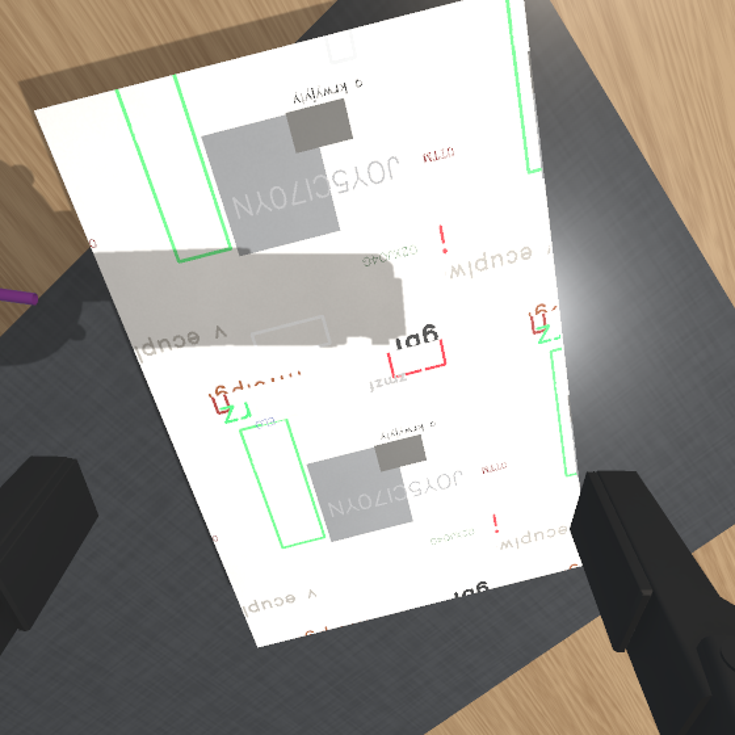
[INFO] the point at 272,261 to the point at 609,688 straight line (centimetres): 28.2
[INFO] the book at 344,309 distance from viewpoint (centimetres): 16.5
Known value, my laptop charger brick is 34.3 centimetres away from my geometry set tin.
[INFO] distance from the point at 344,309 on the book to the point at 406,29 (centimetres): 7.8
